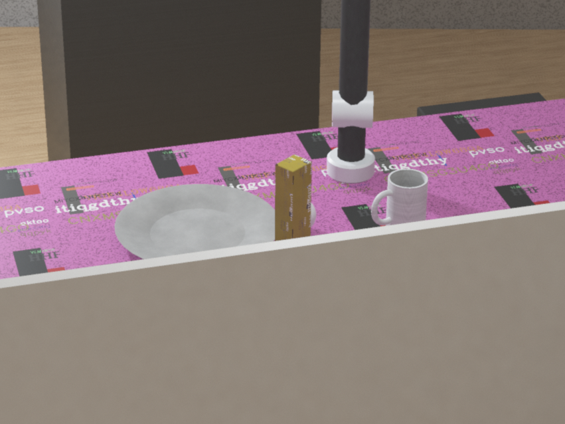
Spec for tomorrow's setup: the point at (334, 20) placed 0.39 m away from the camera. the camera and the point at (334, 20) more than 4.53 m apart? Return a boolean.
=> True
